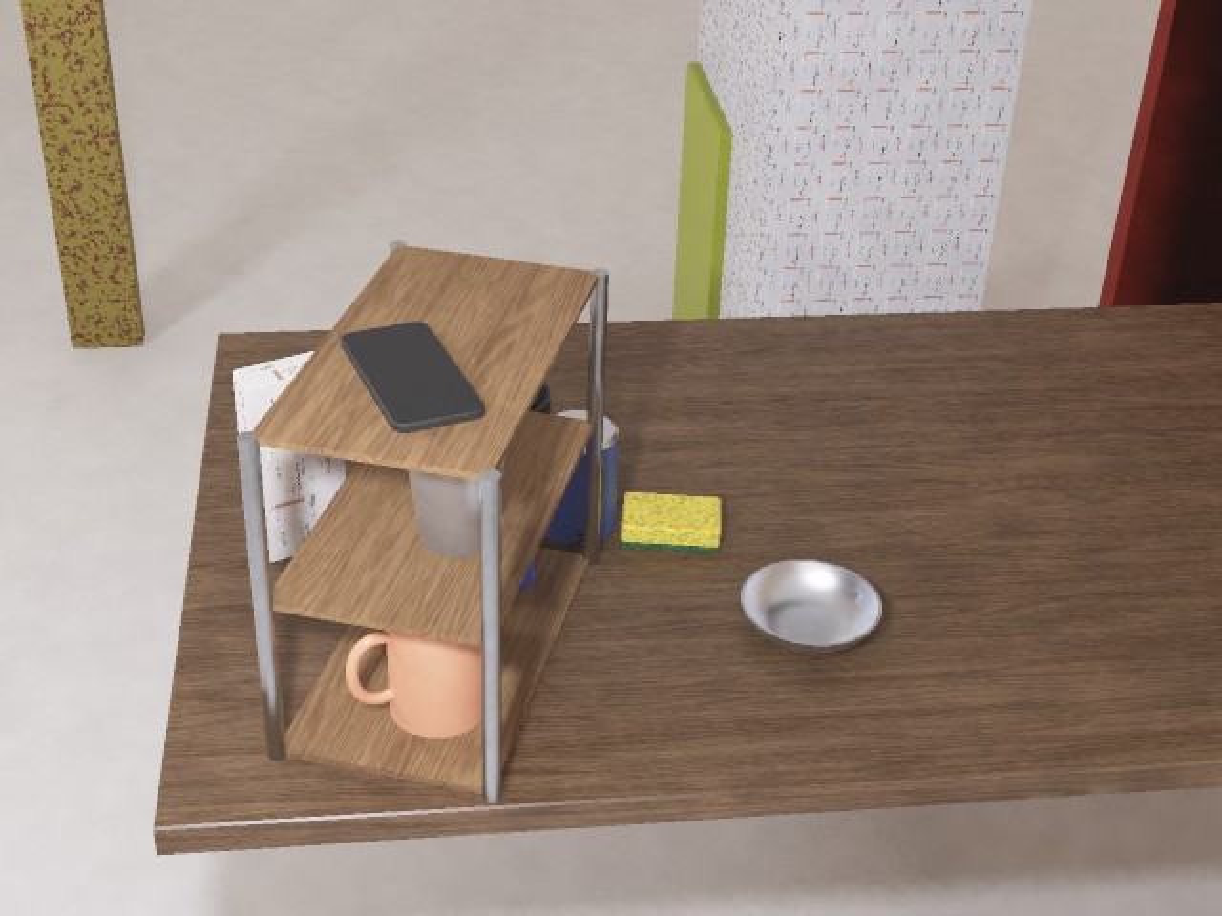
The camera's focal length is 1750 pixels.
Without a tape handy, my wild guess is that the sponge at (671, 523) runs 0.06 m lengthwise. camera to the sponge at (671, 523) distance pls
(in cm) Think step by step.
Real size: about 8.9 cm
Opposite edges: (624, 519), (719, 525)
Size in pixels = sqrt((719 - 624)^2 + (525 - 519)^2) = 95 px
Distance = focal length * real size / size in pixels = 1750 * 8.9 / 95 = 163.9 cm
